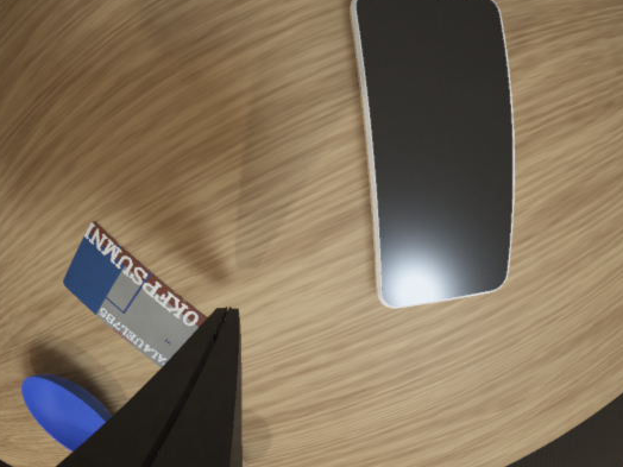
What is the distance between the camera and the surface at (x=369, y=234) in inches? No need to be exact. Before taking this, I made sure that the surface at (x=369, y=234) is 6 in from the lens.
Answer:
6 in
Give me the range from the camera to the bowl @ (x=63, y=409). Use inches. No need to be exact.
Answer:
8 in
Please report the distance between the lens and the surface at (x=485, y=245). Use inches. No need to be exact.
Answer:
6 in
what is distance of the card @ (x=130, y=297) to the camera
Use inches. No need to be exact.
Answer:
6 in
